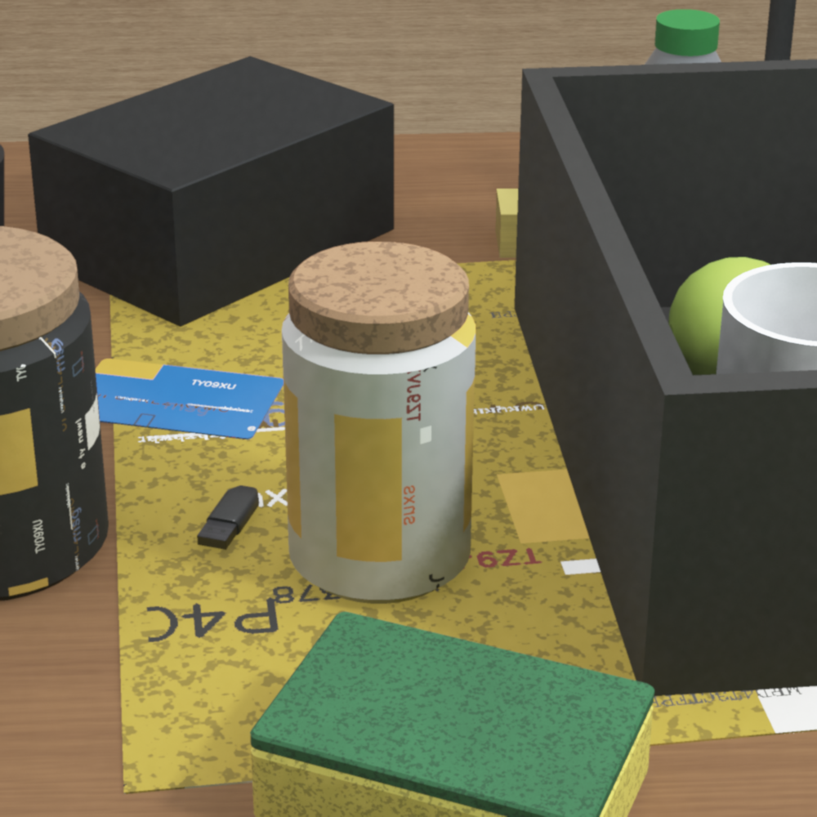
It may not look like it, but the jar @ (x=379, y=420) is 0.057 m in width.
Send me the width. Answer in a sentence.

In reality, the jar @ (x=379, y=420) is 0.057 m wide.

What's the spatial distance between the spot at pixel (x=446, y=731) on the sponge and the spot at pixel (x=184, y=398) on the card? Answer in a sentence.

The direct distance between the spot at pixel (x=446, y=731) on the sponge and the spot at pixel (x=184, y=398) on the card works out to 0.247 m.

